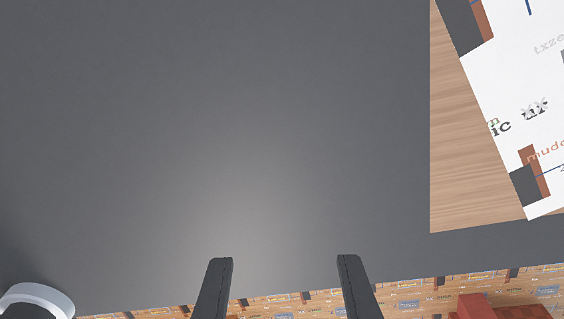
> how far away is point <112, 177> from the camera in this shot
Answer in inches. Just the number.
12.6
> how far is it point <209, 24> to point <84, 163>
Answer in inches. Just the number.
7.6
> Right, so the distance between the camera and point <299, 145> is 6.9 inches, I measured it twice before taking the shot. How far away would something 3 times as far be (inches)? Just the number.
20.7
